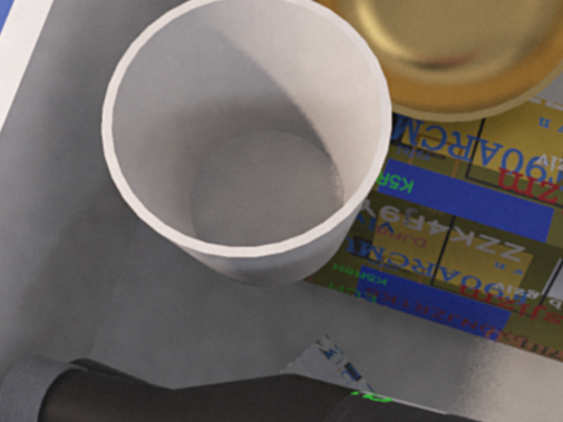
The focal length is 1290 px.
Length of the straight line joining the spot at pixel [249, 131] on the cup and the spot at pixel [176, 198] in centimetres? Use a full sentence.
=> Taking depth into account, the spot at pixel [249, 131] on the cup and the spot at pixel [176, 198] are 4.3 centimeters apart.
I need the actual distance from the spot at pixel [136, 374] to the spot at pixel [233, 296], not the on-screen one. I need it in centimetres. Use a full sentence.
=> A straight line from the spot at pixel [136, 374] to the spot at pixel [233, 296] would be 5.6 centimeters long.
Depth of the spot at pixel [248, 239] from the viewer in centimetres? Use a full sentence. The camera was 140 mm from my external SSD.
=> In camera coordinates, the spot at pixel [248, 239] has a depth of 47.6 centimeters.
